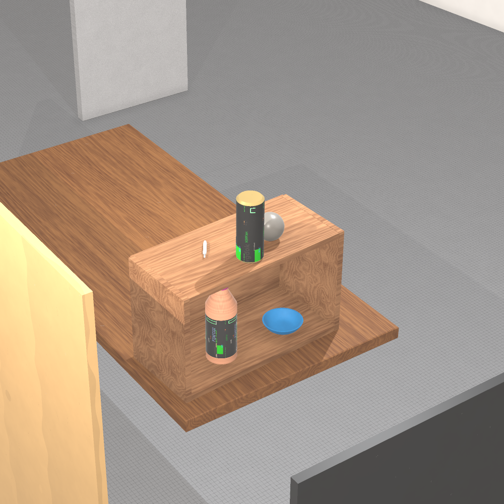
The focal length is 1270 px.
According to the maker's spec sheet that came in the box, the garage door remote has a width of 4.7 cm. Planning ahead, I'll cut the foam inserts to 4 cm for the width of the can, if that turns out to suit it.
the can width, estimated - 5 cm
